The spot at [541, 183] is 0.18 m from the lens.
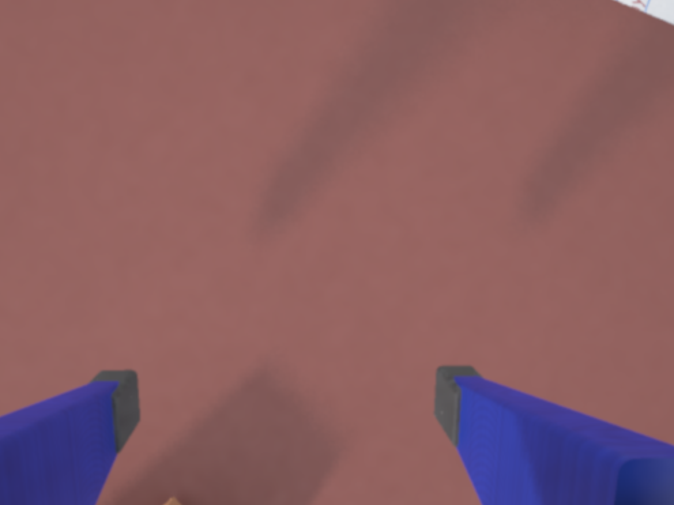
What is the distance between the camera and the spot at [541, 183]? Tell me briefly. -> The camera depth at the spot at [541, 183] is 0.18 m.
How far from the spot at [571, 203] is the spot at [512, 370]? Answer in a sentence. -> Measured in 3D, the distance from the spot at [512, 370] to the spot at [571, 203] is 0.062 m.
